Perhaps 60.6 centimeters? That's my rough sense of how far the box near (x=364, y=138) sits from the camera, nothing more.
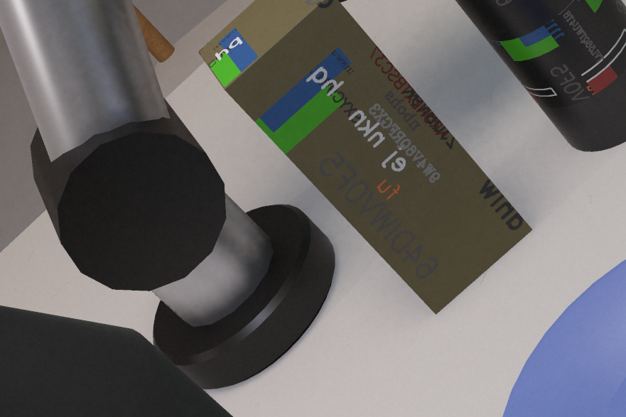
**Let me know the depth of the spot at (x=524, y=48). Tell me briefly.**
The range from the camera to the spot at (x=524, y=48) is 82.4 centimeters.

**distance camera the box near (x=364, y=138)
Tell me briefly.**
Along the camera's viewing axis, the box near (x=364, y=138) is 80.2 centimeters out.

